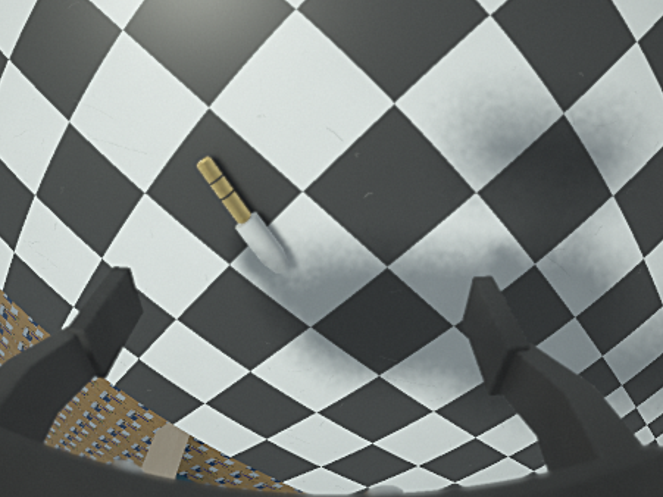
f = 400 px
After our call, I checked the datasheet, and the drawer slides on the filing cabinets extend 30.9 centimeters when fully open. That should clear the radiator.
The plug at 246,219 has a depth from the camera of 15.4 centimeters.
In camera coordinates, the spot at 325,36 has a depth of 12.5 centimeters.
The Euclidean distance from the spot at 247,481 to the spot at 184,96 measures 212.7 centimeters.
